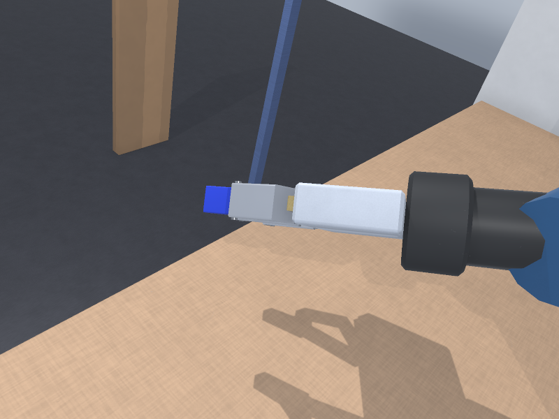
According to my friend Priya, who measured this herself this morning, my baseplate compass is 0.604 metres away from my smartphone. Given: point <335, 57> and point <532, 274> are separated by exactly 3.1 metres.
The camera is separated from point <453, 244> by 0.251 metres.
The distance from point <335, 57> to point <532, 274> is 3.1 metres.
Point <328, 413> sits 0.301 metres from the camera.
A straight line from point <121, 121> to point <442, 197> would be 1.612 metres long.
